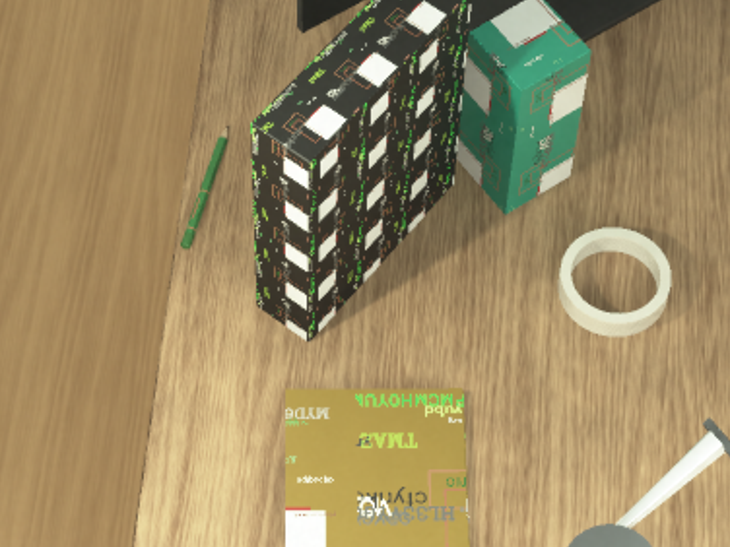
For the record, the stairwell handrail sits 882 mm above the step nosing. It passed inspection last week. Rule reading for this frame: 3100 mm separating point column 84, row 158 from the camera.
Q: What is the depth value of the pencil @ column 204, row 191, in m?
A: ~2.12 meters
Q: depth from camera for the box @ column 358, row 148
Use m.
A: ~1.89 meters
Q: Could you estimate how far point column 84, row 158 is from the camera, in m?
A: 3.1 meters
